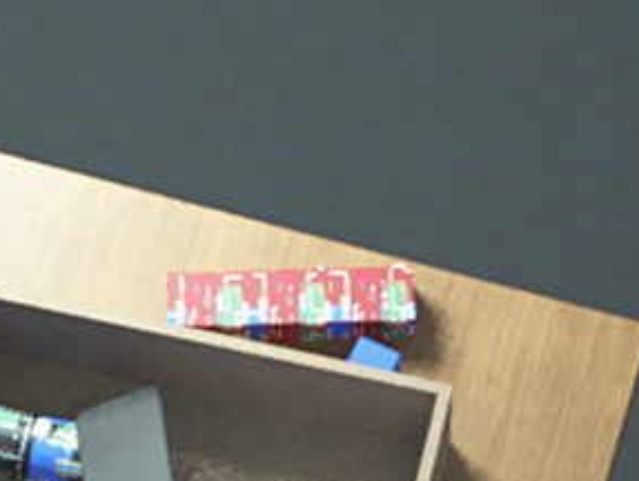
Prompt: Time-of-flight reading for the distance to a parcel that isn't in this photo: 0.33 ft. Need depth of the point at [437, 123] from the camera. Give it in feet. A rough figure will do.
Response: 18 ft

